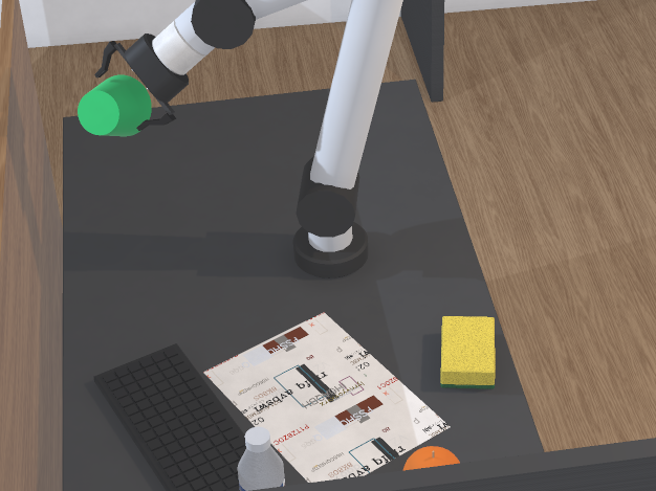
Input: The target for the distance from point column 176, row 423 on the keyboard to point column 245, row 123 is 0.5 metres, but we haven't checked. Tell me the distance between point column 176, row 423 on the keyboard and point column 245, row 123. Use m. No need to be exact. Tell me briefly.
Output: Roughly 0.7 metres in a straight line.
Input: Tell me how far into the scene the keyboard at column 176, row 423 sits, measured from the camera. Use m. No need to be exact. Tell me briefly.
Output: Close to 2 metres.
